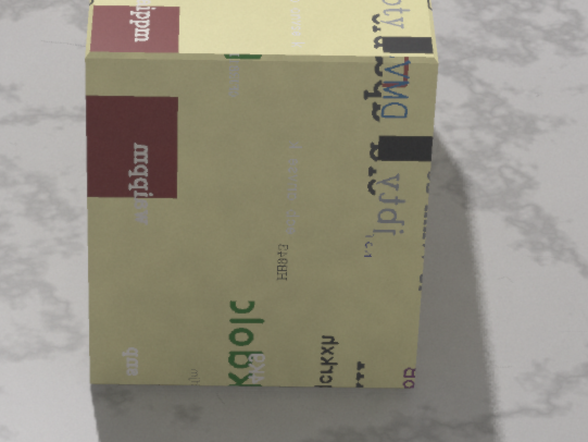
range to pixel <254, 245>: 474 mm
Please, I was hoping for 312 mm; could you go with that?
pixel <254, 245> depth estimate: 474 mm
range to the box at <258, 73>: 452 mm
